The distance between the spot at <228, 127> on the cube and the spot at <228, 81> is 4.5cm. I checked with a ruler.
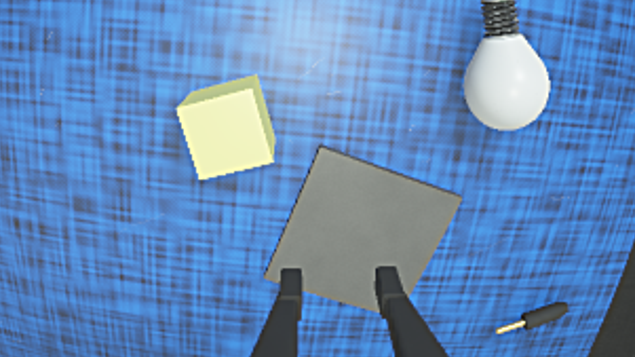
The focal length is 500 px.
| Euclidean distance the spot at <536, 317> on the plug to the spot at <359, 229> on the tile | 16.6cm |
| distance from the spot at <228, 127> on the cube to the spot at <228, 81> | 4.5cm |
